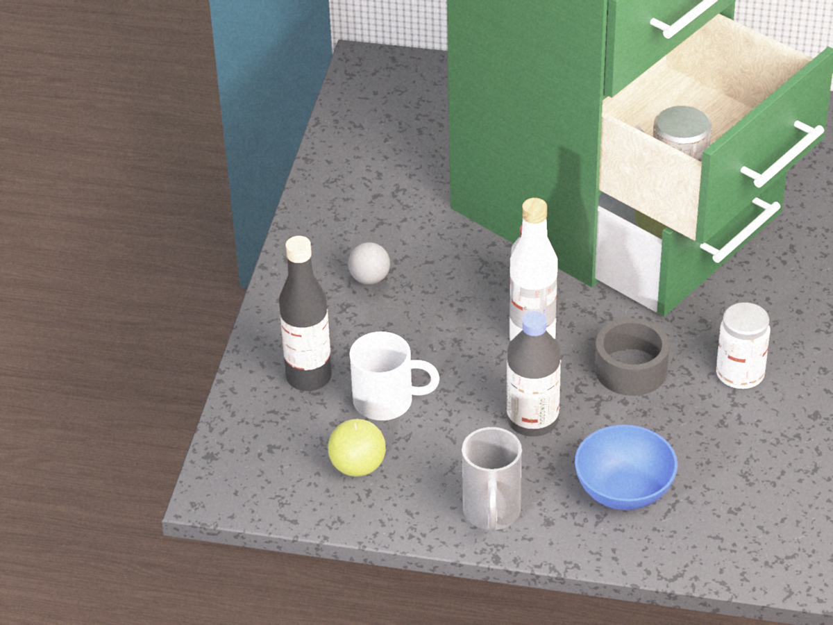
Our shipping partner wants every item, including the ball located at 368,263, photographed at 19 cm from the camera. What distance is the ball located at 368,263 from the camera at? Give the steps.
Actual size ~ 5.6 cm
Opposite edges: (354, 248), (383, 278)
Size in pixels = sqrt((383 - 354)**2 + (278 - 248)**2) = 42 px
Focal length ~ 2250 px
Depth = focal length * actual size / size in pixels = 2250 * 5.6 / 42 = 300.0 cm
